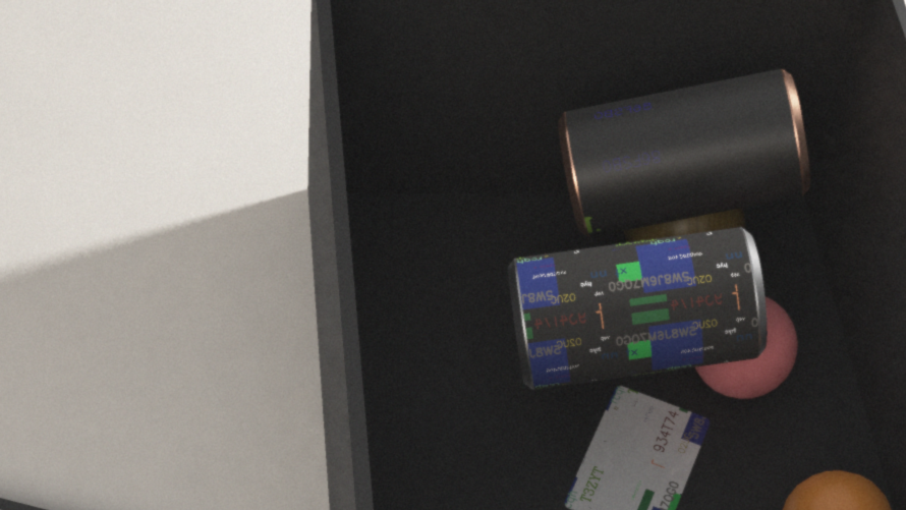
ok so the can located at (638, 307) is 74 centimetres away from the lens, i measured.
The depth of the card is 80.3 centimetres.
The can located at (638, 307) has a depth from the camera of 74 centimetres.
